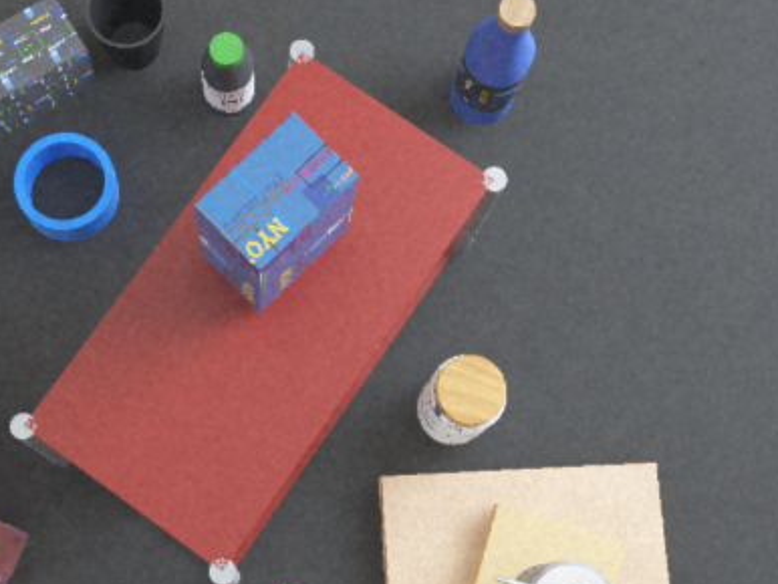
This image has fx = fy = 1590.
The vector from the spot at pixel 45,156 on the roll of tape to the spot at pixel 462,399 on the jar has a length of 1.5 ft.
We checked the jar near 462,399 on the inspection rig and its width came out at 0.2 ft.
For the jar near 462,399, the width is 0.2 ft.
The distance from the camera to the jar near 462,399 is 4.4 ft.
